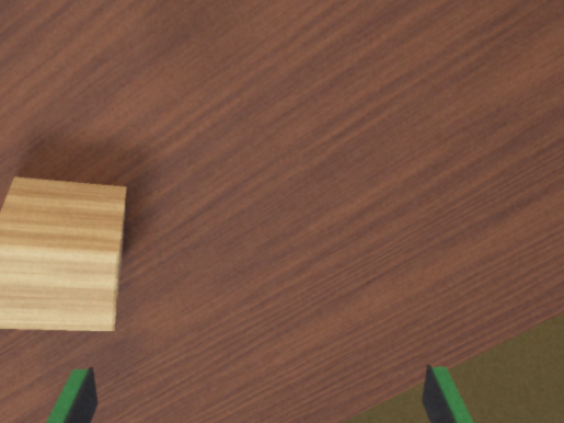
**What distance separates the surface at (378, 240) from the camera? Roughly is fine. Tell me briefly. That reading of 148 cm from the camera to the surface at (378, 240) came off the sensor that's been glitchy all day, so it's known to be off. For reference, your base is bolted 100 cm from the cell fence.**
It's about 22 cm away.

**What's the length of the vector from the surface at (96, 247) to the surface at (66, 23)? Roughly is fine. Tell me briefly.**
About 6 cm apart.

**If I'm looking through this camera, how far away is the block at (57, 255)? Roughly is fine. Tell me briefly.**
It's roughly 15 cm from the lens.

